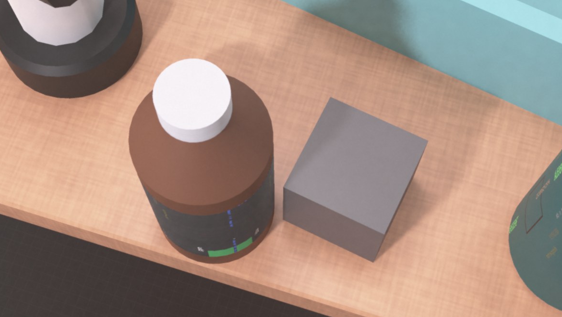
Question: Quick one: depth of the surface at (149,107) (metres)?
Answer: Seen from the camera, the surface at (149,107) lies at a depth of 0.38 metres.

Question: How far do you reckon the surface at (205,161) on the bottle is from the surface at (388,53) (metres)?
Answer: The Euclidean distance from the surface at (205,161) on the bottle to the surface at (388,53) measures 0.18 metres.

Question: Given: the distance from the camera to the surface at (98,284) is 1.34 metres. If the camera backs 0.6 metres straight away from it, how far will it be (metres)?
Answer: Going by the figure you gave, it's 1.94 metres.

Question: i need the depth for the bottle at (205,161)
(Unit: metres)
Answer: Measured from the camera, the bottle at (205,161) is 0.34 metres away.

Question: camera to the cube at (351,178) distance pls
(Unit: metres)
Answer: Relative to the camera, the cube at (351,178) sits at a depth of 0.4 metres.

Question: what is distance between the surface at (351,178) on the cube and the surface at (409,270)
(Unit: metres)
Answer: Straight-line distance, the surface at (351,178) on the cube to the surface at (409,270): 0.07 metres.

